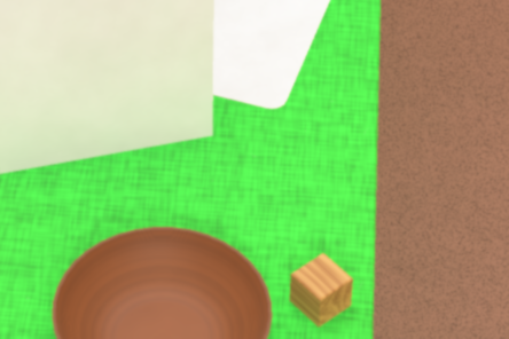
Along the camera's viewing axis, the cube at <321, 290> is 1.9 m out.
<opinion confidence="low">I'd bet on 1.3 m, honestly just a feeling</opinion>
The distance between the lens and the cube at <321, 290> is 1.9 m.
